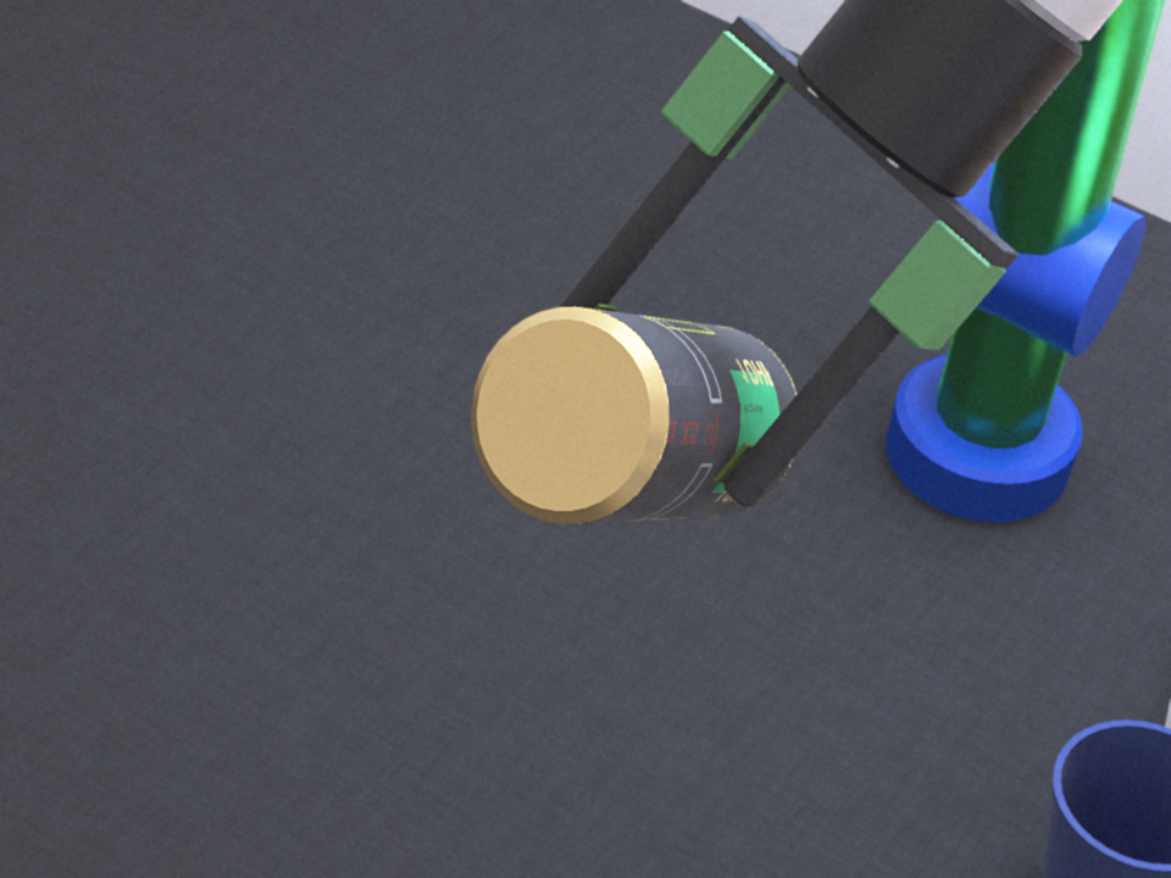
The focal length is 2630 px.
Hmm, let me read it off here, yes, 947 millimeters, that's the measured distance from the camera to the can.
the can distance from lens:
947 millimeters
